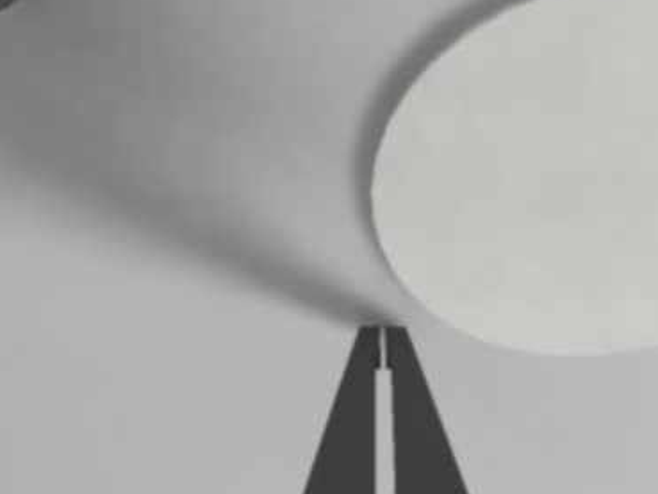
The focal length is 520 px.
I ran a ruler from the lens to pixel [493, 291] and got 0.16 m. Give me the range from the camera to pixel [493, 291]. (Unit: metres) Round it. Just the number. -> 0.16
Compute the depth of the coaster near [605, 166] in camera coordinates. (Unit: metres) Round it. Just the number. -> 0.13
